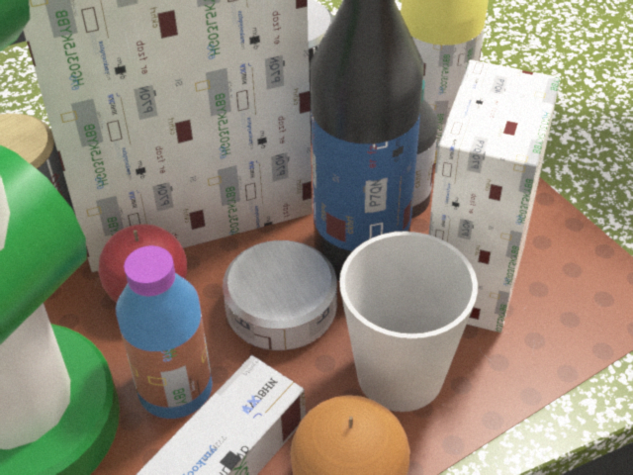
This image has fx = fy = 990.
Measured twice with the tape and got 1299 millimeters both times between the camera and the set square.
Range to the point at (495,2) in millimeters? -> 1028
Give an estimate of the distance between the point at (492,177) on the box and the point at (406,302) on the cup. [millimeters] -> 124
